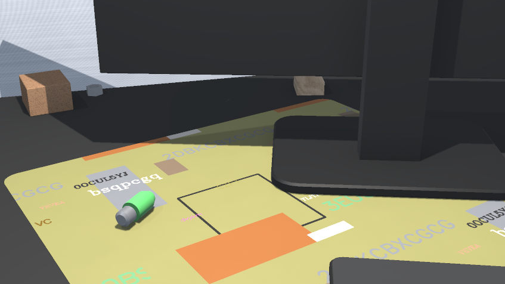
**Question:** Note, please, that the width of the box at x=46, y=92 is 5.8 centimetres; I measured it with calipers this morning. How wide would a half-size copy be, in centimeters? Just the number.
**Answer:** 2.9

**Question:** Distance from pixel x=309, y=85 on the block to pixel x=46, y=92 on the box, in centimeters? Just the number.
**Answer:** 32.3

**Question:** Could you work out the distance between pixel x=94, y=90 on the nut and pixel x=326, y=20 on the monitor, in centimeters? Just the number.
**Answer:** 35

